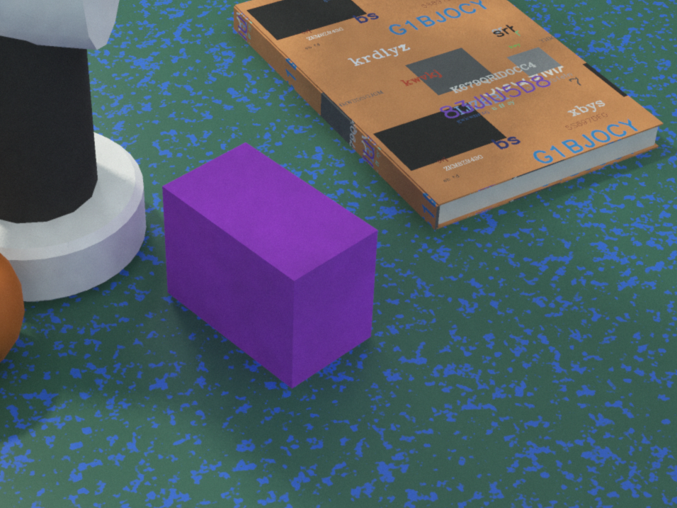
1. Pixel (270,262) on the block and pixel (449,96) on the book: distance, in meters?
0.239 m
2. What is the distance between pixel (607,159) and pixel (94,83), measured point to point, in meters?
0.307 m
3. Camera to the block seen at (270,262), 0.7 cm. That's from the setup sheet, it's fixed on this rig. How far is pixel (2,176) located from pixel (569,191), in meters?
0.312 m
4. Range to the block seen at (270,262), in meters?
About 0.704 m, going by the photo. Is 0.7 cm a typo?
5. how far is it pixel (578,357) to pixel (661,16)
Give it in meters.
0.334 m
